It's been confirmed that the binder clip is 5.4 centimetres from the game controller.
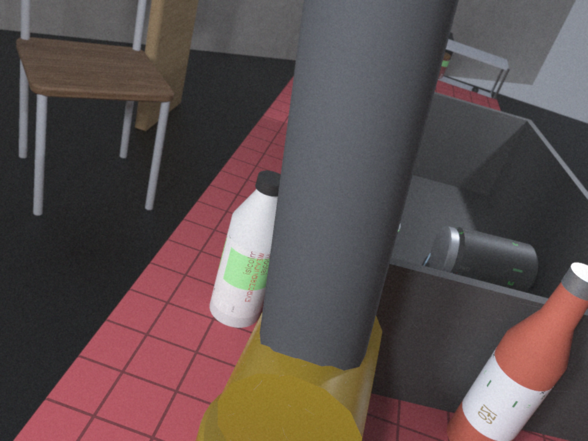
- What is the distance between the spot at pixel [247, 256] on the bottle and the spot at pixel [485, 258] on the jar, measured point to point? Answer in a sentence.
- It's about 36.1 centimetres.
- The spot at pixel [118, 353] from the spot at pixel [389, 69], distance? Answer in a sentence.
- I get 42.2 centimetres.
